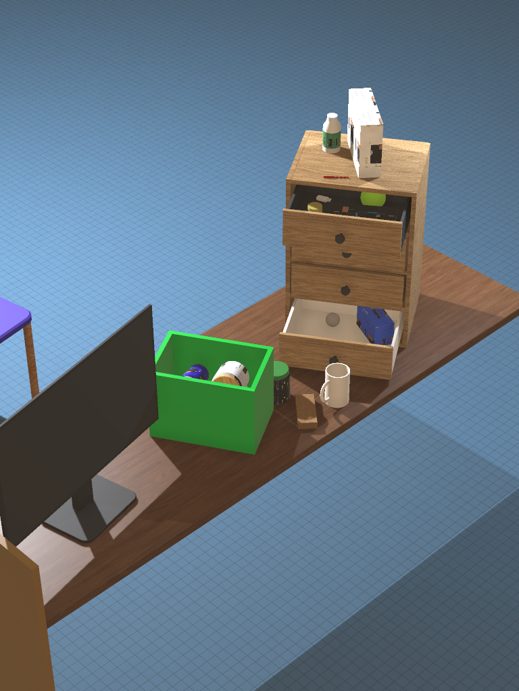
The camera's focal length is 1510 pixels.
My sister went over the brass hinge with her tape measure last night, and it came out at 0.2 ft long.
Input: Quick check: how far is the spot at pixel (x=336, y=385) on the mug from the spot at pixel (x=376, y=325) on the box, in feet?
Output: Approximately 1 ft.
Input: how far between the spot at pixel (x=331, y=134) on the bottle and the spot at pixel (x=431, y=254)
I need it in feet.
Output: Approximately 2.4 ft.
